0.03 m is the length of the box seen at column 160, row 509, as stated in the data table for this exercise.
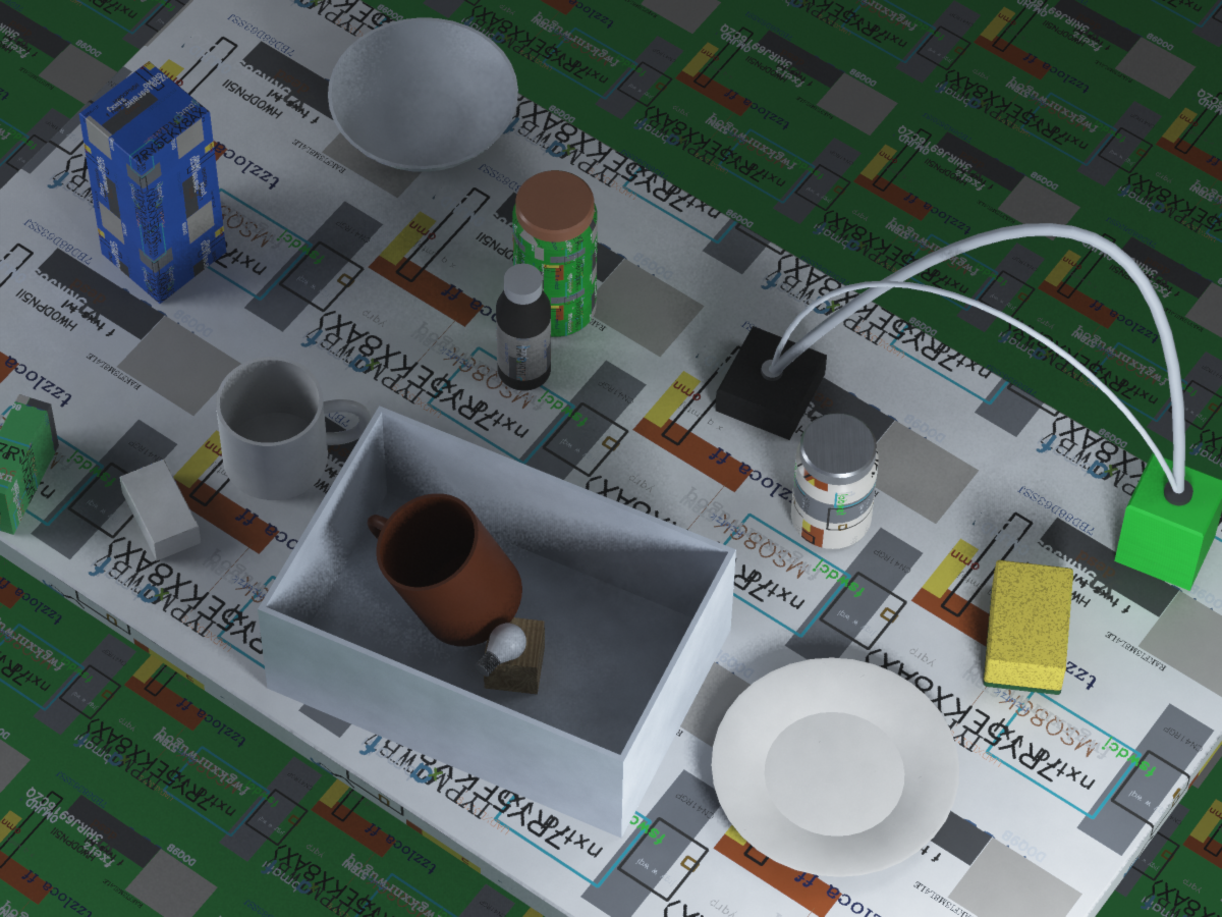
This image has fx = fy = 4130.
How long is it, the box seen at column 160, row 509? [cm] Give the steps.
Physical size = 3.0 cm (from the question)
So the length is 3.0 cm.
